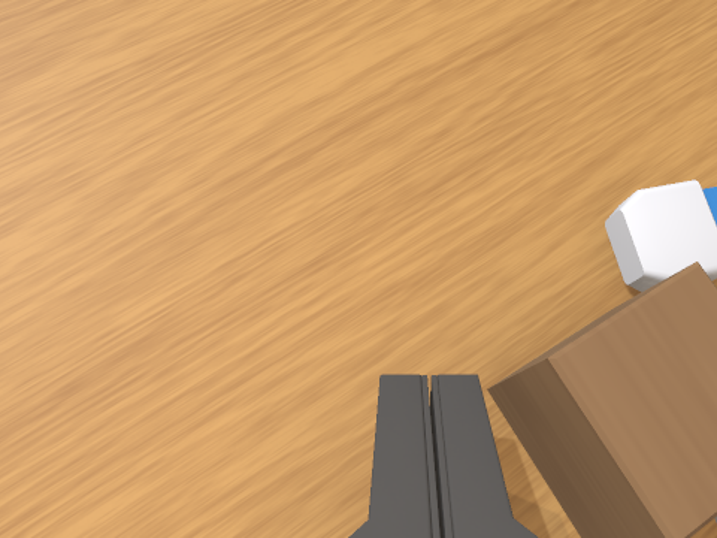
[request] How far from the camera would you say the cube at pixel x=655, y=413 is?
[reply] 0.134 metres.
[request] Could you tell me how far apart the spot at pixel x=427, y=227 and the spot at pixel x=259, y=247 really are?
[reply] 0.043 metres.
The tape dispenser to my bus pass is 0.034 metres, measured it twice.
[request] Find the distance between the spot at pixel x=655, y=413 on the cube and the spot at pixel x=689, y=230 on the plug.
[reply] 0.063 metres.
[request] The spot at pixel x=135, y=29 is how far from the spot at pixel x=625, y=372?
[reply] 0.147 metres.
